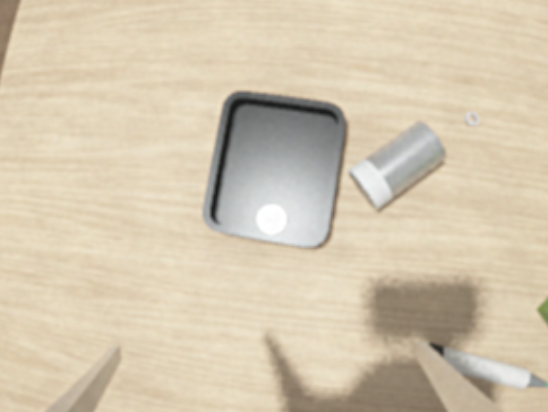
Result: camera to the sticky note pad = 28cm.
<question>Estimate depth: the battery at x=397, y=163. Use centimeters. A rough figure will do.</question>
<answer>30cm</answer>
